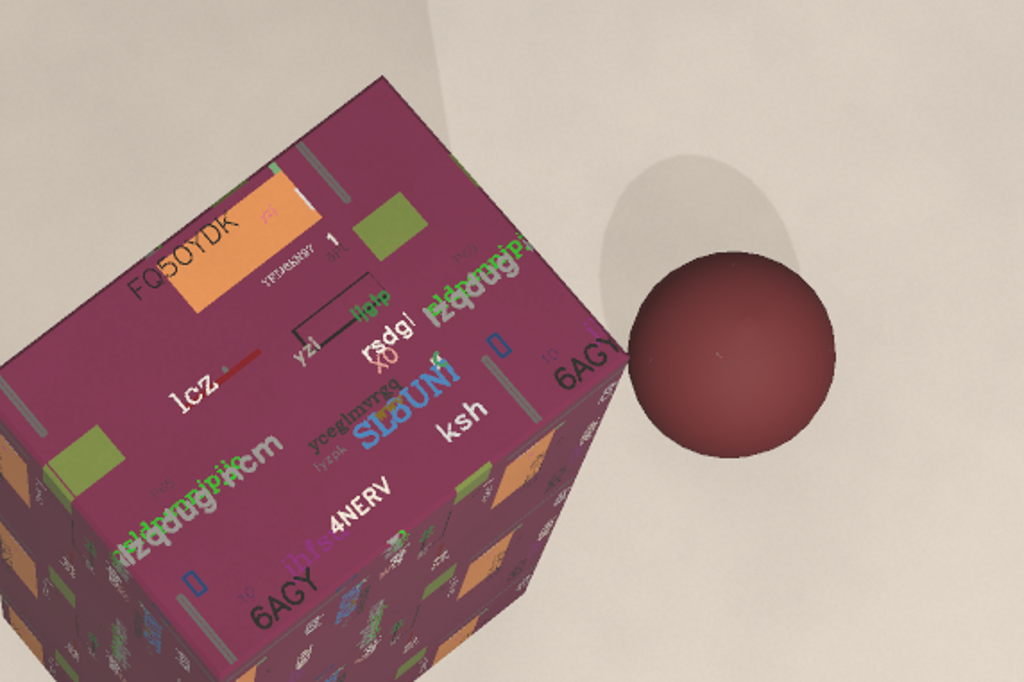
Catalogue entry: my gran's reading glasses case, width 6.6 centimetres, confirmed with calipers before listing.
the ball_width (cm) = 4.2
